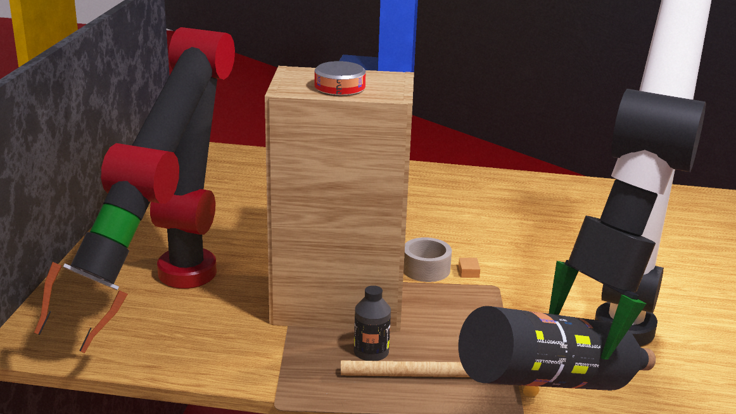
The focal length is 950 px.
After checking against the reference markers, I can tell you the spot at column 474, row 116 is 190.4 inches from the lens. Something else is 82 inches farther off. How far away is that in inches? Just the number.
272.4

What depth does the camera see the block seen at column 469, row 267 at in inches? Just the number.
75.2

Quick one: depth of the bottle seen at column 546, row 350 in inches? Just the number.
42.8

